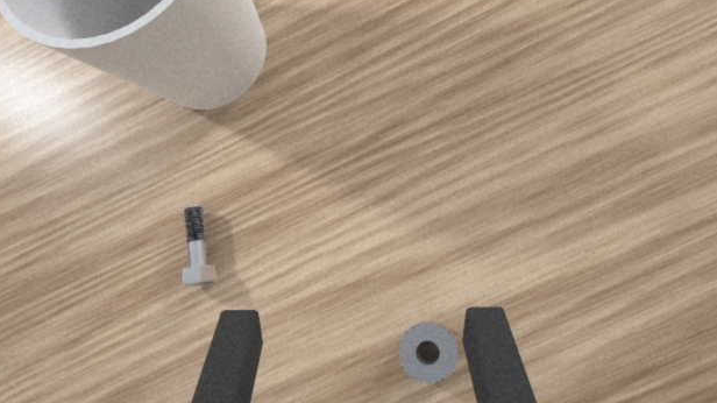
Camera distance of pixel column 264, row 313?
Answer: 21 centimeters
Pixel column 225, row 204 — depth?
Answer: 22 centimeters
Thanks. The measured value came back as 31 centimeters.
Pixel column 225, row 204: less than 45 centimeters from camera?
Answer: Yep
